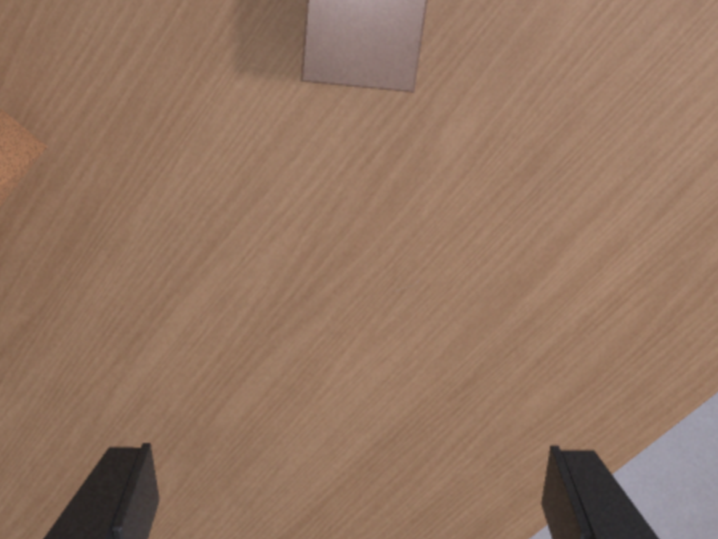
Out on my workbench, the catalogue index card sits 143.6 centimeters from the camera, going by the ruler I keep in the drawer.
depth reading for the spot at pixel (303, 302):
39.5 centimeters
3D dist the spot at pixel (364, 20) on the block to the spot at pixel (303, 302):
15.4 centimeters
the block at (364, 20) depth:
29.1 centimeters
